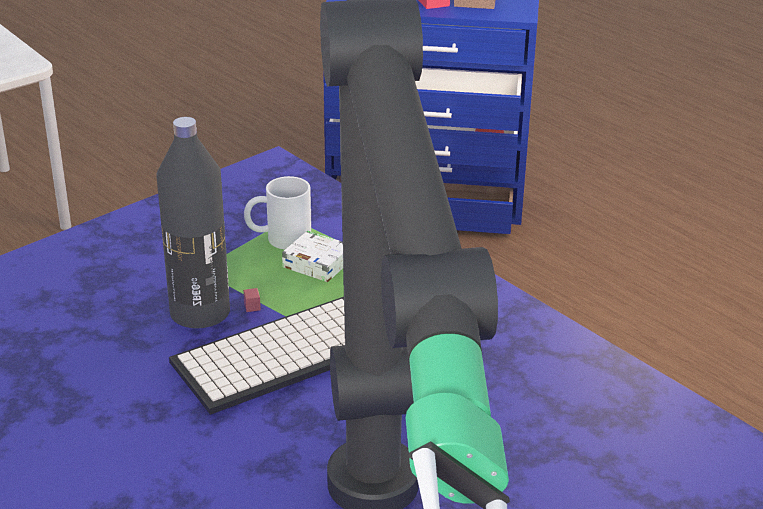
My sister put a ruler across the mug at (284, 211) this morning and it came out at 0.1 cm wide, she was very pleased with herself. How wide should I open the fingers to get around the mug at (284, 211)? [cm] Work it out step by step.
0.1 cm can't be right, so I'll go by the picture.
Distance from the camera ≈ 206.5 cm
Opposite edges: (262, 232), (309, 188)
Apparent size = sqrt((309 - 262)^2 + (232 - 188)^2) = 64 px
Focal length ≈ 1310 px
Physical size = distance from the camera * apparent size / focal length = 206.5 * 64 / 1310 = 10.1 cm
